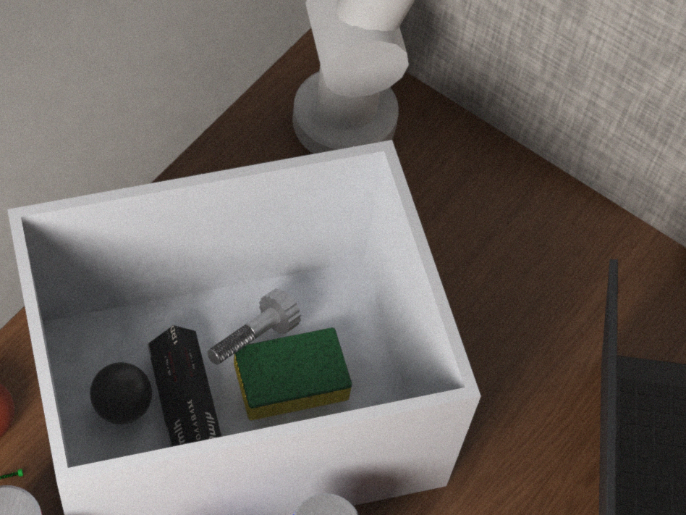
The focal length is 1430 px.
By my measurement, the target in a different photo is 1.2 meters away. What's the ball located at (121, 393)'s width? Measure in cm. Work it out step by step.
Depth ≈ 152.0 cm
Opposite edges: (90, 393), (151, 393)
Size in pixels = 151 - 90 = 61 px
True size = depth · size in pixels / focal length = 152.0 · 61 / 1430 = 6.5 cm
